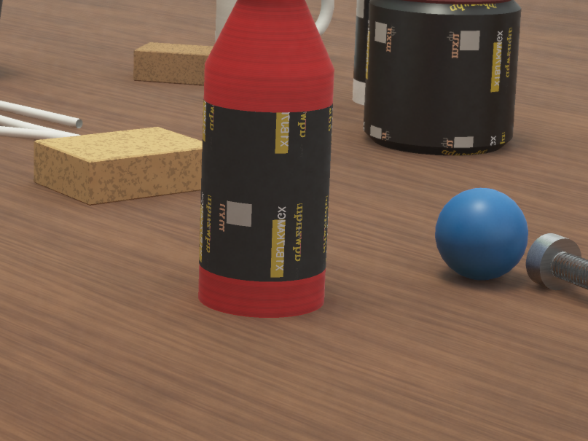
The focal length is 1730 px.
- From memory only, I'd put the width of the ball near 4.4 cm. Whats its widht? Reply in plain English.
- The physical width of the ball comes out to 3.9 cm.
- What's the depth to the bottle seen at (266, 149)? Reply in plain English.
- The bottle seen at (266, 149) is at a depth of 67.8 cm.
